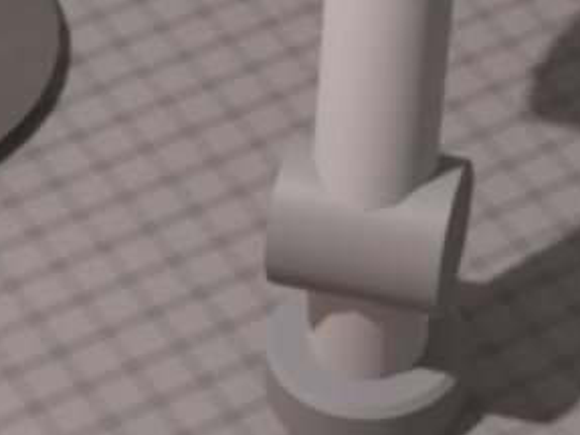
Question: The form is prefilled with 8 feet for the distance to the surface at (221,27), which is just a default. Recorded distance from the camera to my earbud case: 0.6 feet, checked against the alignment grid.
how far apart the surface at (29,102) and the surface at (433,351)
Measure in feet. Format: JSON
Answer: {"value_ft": 0.9}

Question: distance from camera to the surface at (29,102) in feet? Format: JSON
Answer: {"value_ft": 5.4}

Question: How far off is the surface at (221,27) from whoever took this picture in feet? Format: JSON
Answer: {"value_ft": 5.6}

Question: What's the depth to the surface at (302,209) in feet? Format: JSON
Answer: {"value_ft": 4.6}

